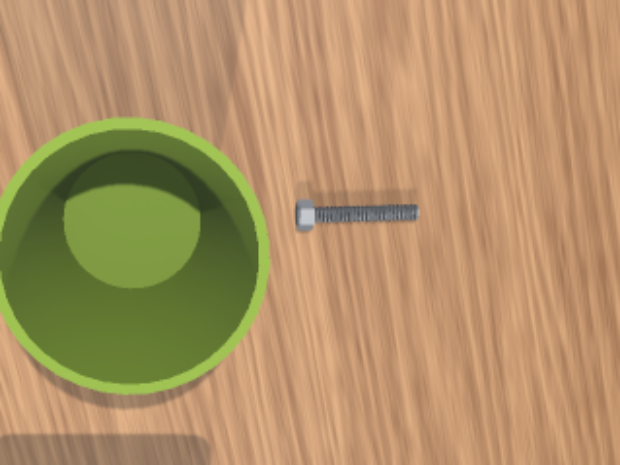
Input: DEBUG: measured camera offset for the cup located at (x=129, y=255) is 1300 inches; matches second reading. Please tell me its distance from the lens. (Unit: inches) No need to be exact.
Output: Roughly 13 inches. The 1300 inches figure must have the wrong number or unit.
